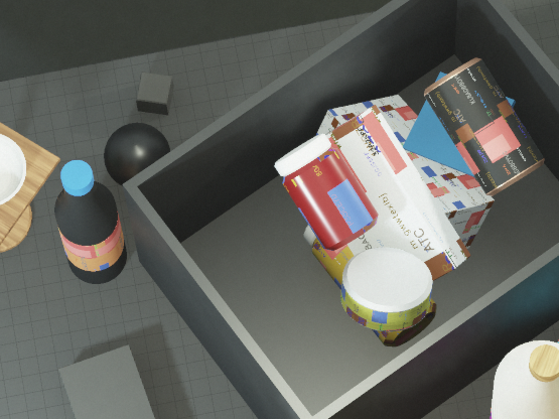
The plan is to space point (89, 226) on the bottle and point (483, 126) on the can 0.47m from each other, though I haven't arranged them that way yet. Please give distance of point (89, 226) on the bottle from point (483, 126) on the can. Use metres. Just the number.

0.39

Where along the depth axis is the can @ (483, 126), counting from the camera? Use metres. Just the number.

3.03

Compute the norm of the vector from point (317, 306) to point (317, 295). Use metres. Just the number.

0.01

